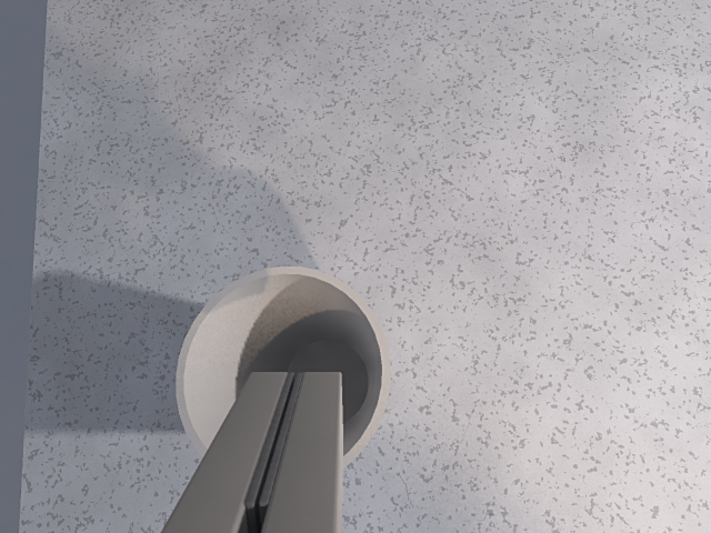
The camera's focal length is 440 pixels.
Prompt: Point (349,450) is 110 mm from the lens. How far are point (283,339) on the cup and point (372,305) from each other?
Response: I get 46 mm.

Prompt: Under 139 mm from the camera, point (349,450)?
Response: yep

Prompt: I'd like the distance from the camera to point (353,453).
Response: That's 109 mm.

